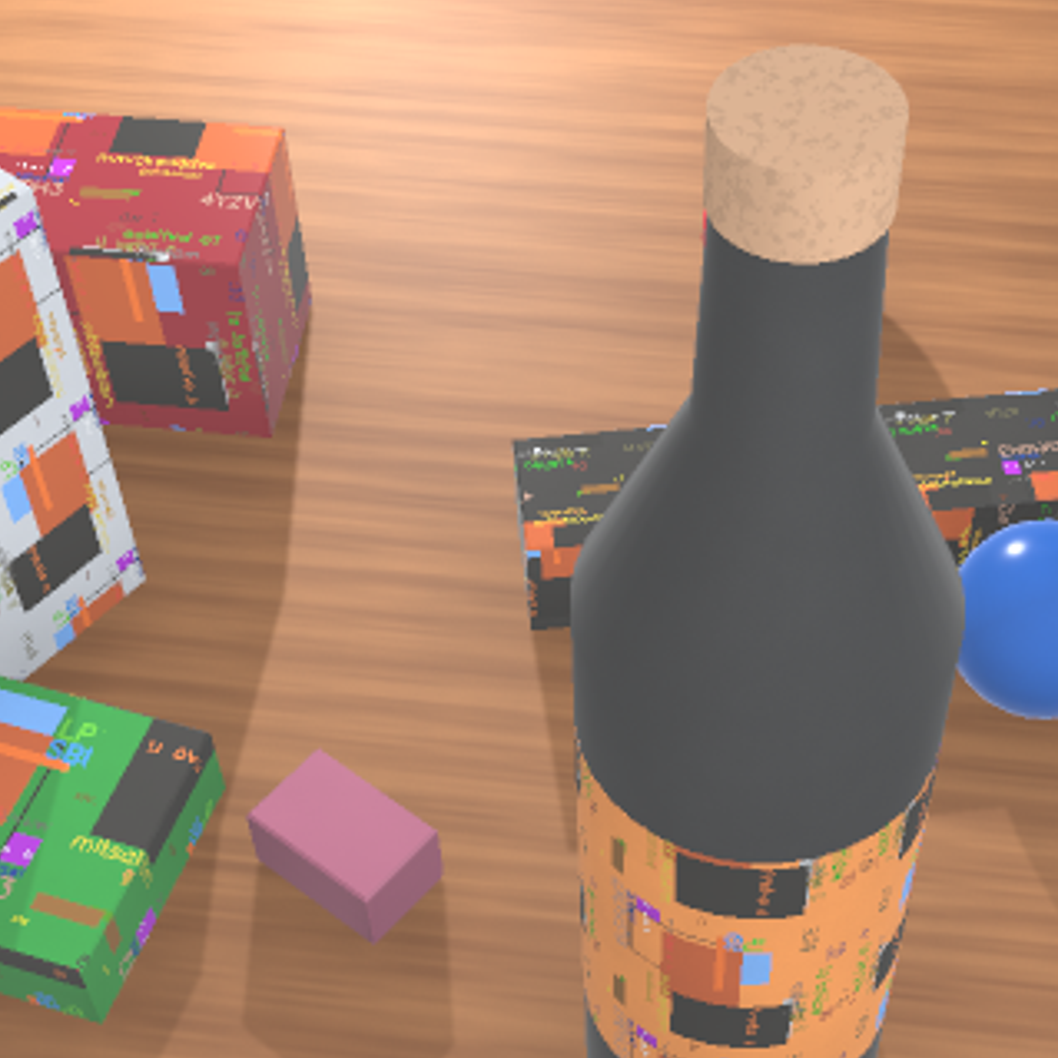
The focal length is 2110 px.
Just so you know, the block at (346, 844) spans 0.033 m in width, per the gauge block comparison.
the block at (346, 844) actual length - 0.049 m
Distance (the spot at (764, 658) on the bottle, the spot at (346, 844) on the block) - 0.22 m
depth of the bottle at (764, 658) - 0.373 m
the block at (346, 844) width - 0.033 m
